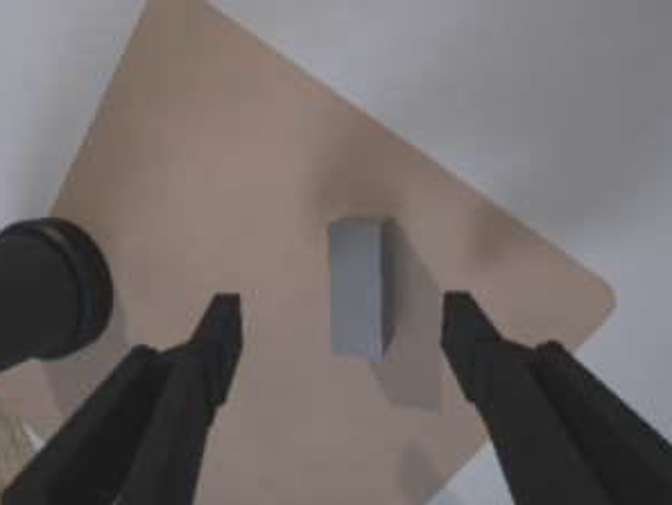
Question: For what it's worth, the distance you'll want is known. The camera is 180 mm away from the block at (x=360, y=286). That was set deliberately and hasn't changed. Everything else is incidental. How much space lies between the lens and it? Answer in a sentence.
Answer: It's 180 mm, as stated.

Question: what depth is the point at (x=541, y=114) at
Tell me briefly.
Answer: 172 mm.

